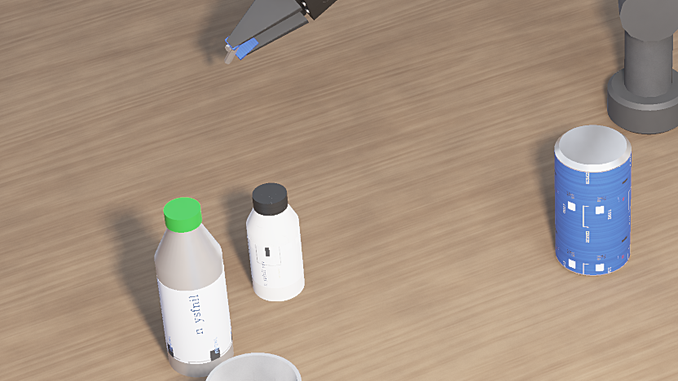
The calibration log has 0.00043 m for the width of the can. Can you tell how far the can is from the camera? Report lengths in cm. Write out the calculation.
0.00043 m can't be right, so I'll go by the picture.
True size ≈ 6.4 cm
Edges: (555, 201), (630, 201)
Size in pixels = 630 - 555 = 75 px
Focal length ≈ 2230 px
Depth = focal length × true size / size in pixels = 2230 × 6.4 / 75 = 190.3 cm
